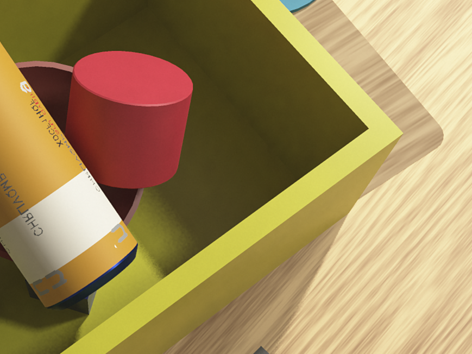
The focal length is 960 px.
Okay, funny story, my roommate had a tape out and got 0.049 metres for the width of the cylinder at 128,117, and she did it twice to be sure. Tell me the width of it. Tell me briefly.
0.049 metres

